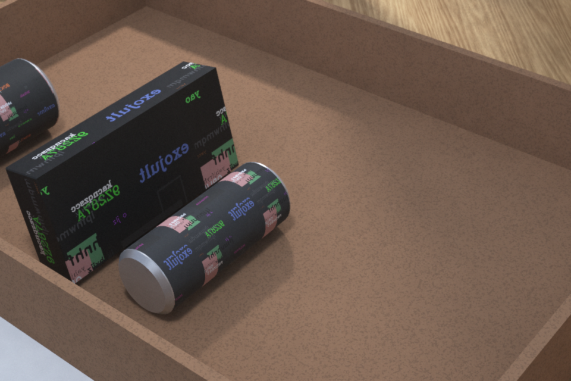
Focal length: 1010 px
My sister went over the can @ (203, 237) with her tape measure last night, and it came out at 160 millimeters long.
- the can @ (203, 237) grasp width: 60 millimeters
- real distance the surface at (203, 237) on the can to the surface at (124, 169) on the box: 100 millimeters
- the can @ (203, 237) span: 160 millimeters
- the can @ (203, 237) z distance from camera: 803 millimeters
